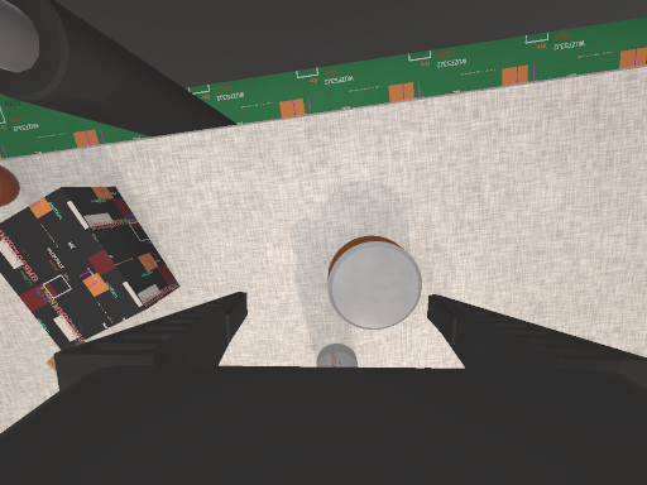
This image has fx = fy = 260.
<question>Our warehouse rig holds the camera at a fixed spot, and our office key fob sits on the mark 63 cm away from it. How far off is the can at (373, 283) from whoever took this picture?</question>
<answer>23.4 cm</answer>
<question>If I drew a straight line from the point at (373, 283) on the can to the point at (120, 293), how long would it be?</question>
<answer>21.4 cm</answer>
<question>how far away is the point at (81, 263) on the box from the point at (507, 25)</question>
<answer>105 cm</answer>
